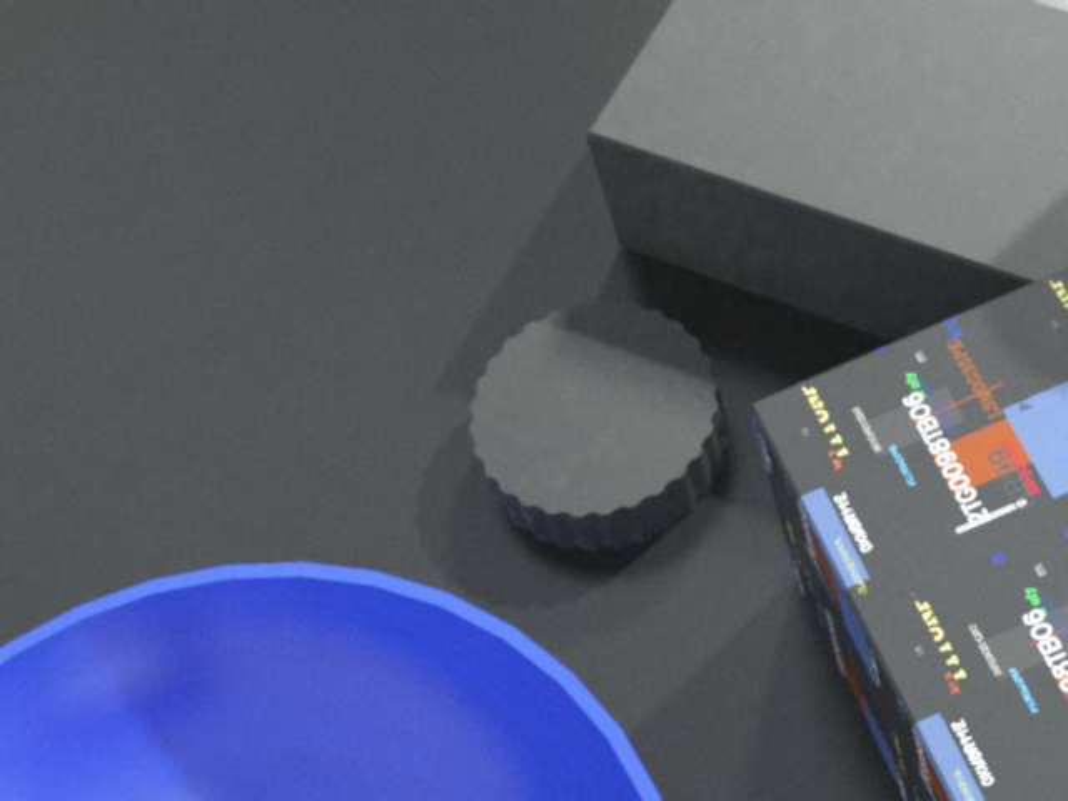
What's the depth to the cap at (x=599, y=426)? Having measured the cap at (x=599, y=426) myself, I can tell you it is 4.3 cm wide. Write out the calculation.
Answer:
Real span = 4.3 cm (given)
Endpoints: (479, 462), (717, 390)
Apparent span = sqrt((717 - 479)^2 + (462 - 390)^2) = 249 px
Focal length: about 2800 px
Depth = focal length * real span / apparent span = 2800 * 4.3 / 249 = 48.4 cm
